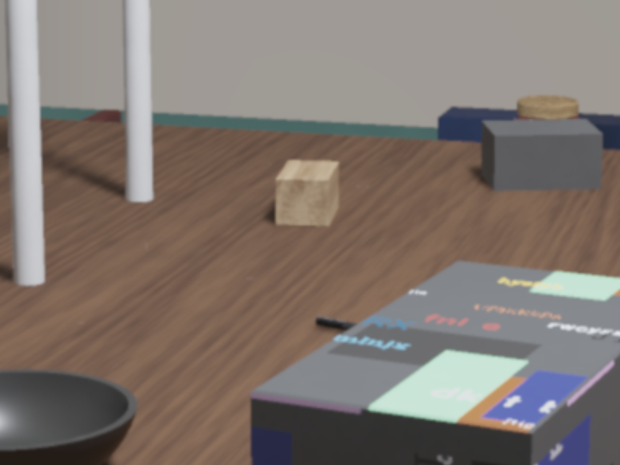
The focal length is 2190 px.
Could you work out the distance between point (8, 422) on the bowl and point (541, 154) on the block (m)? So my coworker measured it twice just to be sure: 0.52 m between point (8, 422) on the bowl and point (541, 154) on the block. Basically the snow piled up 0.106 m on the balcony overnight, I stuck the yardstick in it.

0.52 m

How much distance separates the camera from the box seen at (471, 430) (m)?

0.687 m

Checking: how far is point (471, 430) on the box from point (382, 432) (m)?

0.031 m

